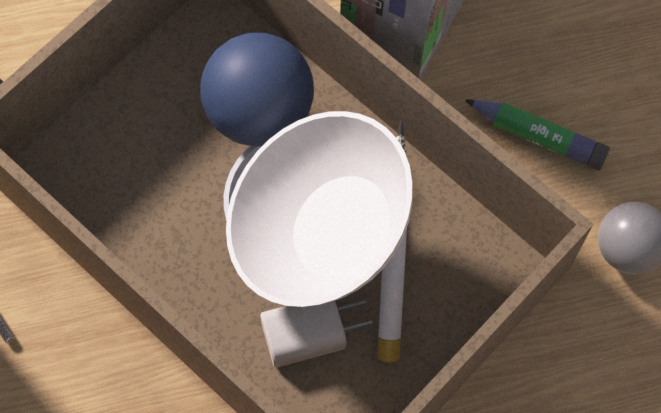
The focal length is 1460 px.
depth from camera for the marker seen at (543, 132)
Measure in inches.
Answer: 35
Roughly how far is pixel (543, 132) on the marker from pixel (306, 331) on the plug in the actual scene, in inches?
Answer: 7.6
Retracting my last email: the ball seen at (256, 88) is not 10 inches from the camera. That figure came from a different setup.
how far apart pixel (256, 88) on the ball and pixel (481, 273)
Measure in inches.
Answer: 6.9
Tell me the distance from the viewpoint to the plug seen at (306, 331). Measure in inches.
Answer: 32.7
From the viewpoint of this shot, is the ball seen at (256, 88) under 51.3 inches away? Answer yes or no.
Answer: yes
